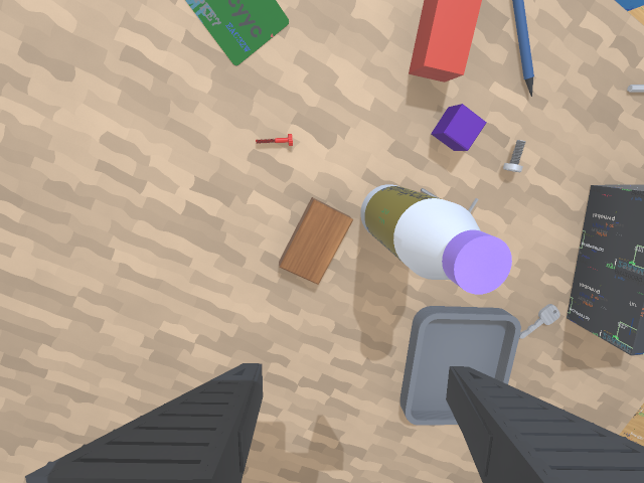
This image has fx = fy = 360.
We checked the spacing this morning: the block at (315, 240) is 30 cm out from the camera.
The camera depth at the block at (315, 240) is 30 cm.
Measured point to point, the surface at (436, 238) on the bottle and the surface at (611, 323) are 24.6 cm apart.
